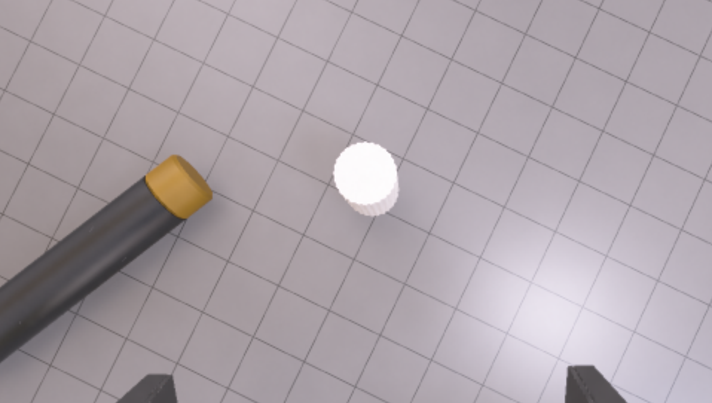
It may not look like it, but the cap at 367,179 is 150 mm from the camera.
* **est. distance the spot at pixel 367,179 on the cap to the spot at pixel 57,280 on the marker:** 98 mm
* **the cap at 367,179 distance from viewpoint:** 150 mm
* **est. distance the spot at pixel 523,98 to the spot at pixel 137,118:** 129 mm
